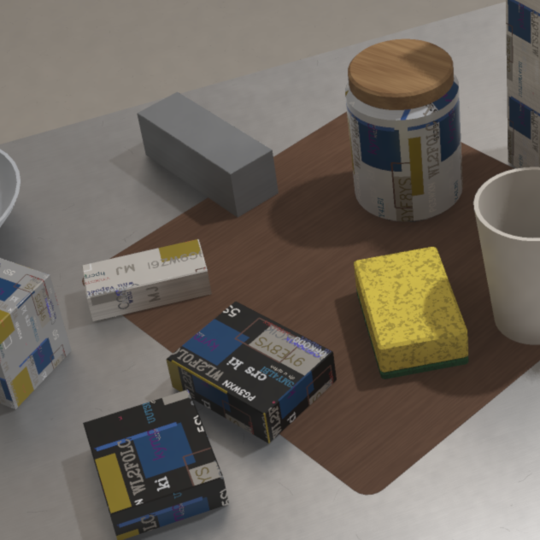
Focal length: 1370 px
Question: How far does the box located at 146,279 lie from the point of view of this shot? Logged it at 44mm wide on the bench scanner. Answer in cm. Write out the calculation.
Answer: Physical span ≈ 4.4 cm, as given
Endpoints: (139, 252), (152, 307)
Span in pixels = sqrt((152 - 139)^2 + (307 - 252)^2) = 57 px
Depth = focal length * physical span / span in pixels = 1370 * 4.4 / 57 = 105.8 cm
